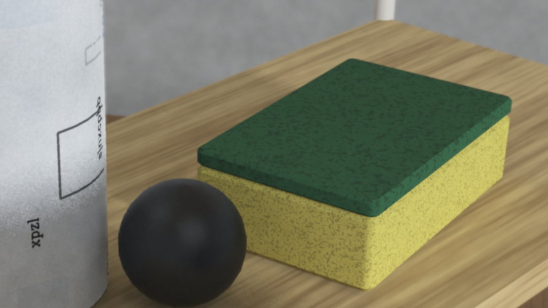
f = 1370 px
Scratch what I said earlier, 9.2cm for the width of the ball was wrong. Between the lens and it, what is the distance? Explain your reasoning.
Actual size ≈ 3.9 cm
Endpoints: (137, 288), (227, 197)
Size in the image = √((227 - 137)² + (288 - 197)²) = 128 px
Depth = focal length · actual size / size in the image = 1370 · 3.9 / 128 = 41.7 cm
